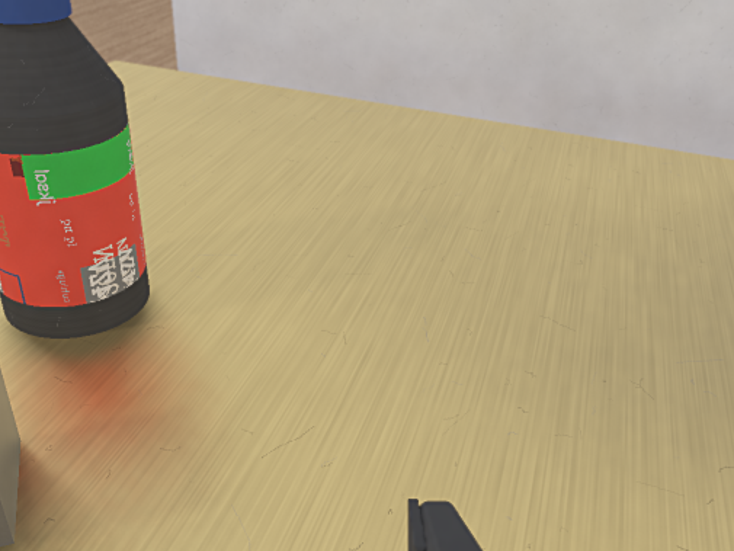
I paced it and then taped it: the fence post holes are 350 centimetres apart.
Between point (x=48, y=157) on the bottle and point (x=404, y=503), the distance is 16.3 centimetres.
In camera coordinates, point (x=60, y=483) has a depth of 22.3 centimetres.
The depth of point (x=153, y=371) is 26.9 centimetres.
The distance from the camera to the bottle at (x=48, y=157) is 24.4 centimetres.
